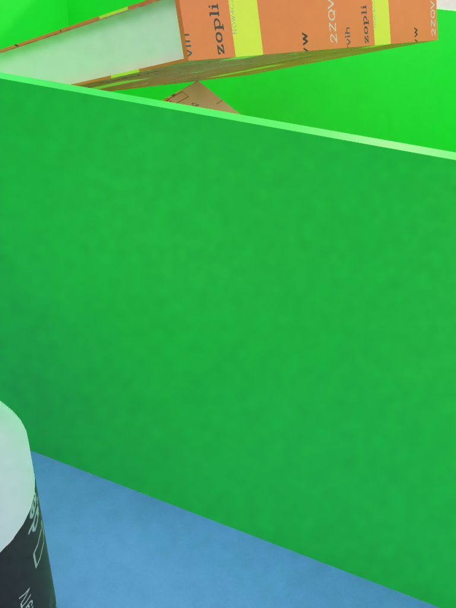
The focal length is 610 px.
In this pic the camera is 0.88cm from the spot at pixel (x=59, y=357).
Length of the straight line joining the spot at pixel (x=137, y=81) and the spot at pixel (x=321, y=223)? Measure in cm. My estimate is 15.7cm.
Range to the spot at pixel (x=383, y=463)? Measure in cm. Maybe 20.7cm.
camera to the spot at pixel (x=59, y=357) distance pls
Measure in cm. That 0.88cm doesn't fit this picture. I'd estimate 24.4cm.
